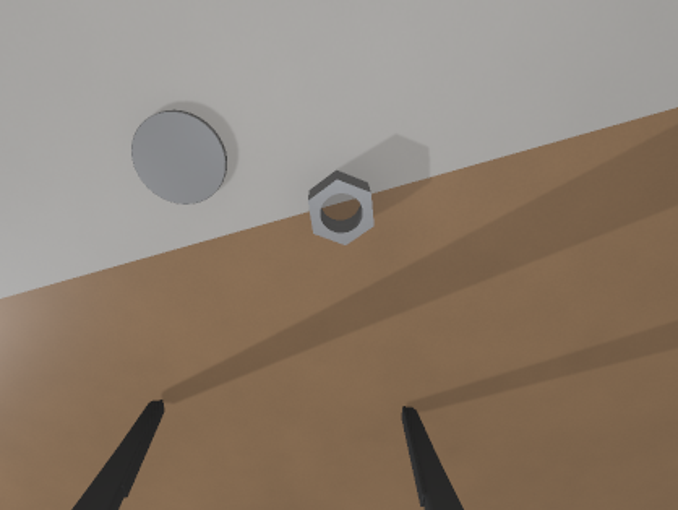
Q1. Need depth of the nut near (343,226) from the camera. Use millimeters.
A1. about 109 mm

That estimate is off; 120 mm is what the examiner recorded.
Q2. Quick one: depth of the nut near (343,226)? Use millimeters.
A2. 120 mm

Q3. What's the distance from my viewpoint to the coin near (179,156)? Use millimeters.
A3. about 111 mm

